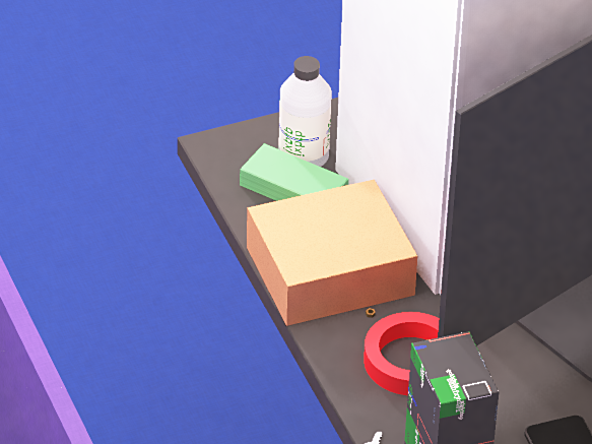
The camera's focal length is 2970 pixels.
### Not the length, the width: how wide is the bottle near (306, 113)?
0.06 m

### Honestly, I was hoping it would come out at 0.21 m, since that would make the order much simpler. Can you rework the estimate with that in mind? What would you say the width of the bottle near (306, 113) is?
0.06 m

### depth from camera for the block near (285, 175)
3.48 m

